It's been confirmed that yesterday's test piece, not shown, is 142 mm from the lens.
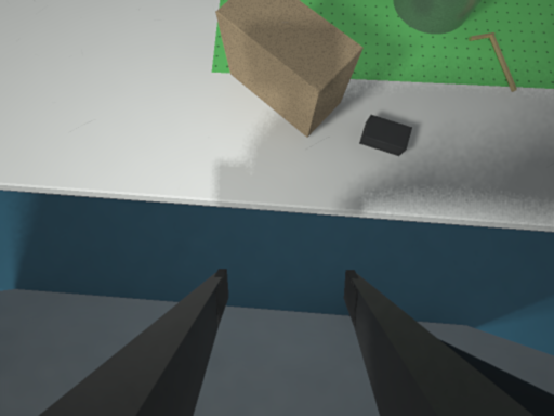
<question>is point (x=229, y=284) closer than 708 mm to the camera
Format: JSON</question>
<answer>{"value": false}</answer>
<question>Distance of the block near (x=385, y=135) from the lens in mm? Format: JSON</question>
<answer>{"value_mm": 253}</answer>
